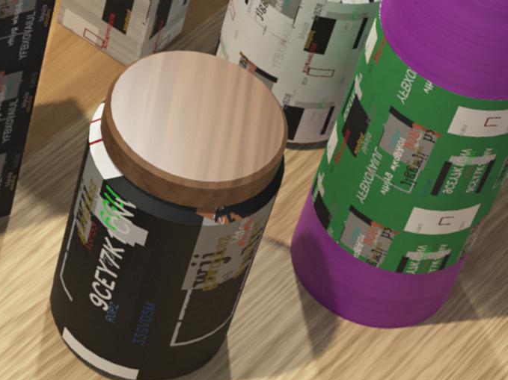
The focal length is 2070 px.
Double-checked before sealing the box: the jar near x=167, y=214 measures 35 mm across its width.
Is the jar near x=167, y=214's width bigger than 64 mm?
no
